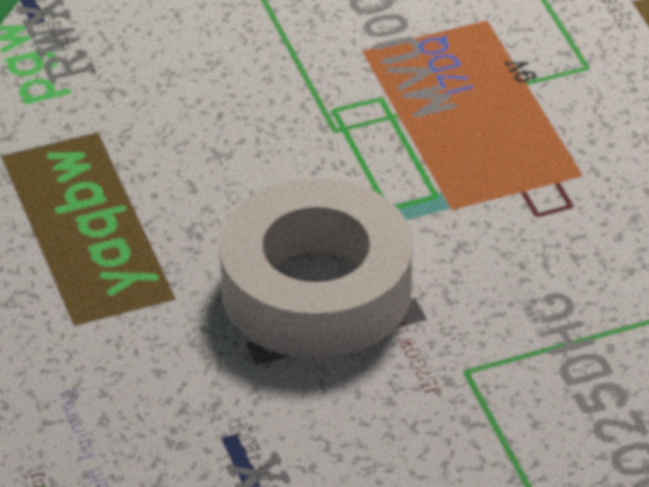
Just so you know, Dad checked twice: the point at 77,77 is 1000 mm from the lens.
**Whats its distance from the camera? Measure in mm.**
1000

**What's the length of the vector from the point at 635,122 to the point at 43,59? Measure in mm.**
184

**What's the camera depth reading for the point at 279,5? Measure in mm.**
1024

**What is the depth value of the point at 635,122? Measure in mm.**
984

